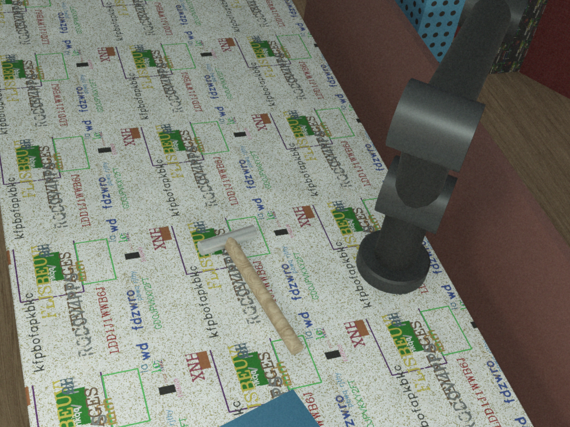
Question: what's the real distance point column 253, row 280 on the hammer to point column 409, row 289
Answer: 0.29 meters.

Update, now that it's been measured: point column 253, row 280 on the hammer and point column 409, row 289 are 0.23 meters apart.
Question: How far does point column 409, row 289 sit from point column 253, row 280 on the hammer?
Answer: 0.23 meters.

